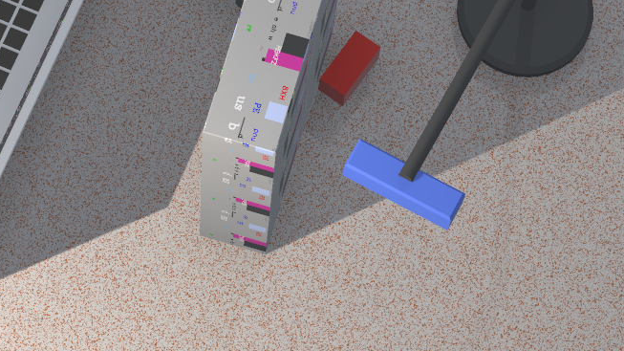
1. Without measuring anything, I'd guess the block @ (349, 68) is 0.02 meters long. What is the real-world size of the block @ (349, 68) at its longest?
approx. 0.06 meters
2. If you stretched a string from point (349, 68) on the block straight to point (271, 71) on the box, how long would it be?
approx. 0.28 meters
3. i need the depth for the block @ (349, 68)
approx. 2.65 meters
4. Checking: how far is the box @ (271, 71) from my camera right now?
approx. 2.37 meters
